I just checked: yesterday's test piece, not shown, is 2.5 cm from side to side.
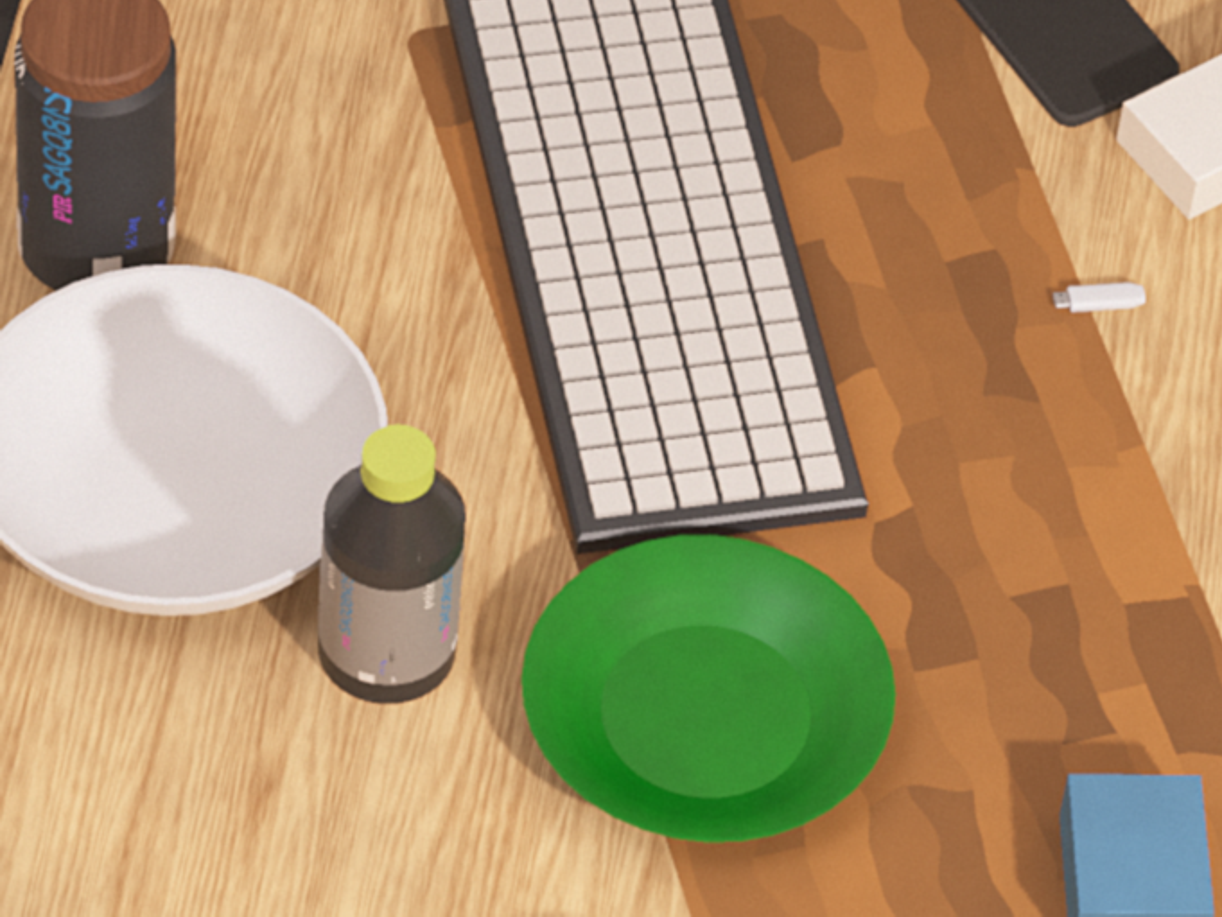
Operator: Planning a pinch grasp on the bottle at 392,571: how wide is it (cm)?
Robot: about 6 cm
